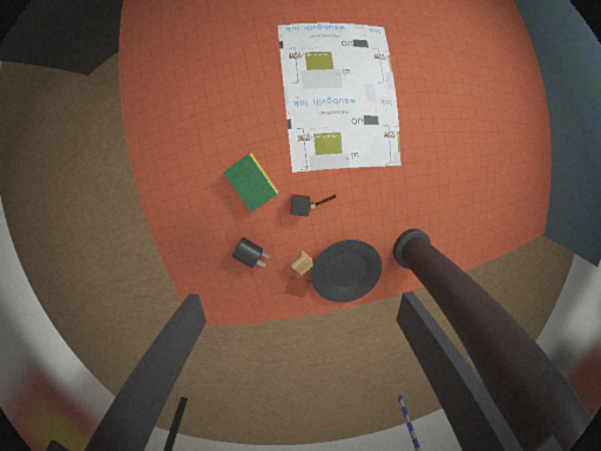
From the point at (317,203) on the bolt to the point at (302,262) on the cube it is 11.4 cm.
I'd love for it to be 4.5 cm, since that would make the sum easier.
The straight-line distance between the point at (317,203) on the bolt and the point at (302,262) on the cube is 11.4 cm.
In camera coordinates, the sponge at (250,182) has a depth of 35.7 cm.
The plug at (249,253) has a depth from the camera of 39.1 cm.
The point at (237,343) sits 149.2 cm from the camera.
